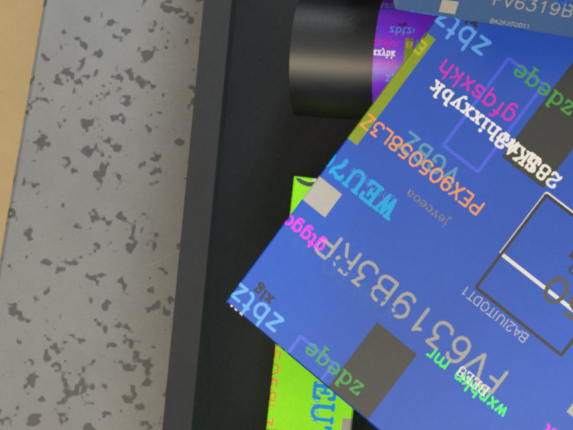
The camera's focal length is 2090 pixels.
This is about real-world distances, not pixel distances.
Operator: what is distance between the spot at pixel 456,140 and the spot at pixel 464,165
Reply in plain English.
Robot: About 1.2 cm, straight-line.
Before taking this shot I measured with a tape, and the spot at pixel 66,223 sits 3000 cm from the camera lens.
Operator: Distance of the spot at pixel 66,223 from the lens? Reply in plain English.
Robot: 3000 cm can't be right. It looks like about 104.9 cm.
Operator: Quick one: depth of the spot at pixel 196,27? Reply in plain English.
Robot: It's roughly 106.8 cm from the lens.
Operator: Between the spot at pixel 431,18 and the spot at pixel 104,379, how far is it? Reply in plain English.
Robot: Estimated: 24.1 cm.
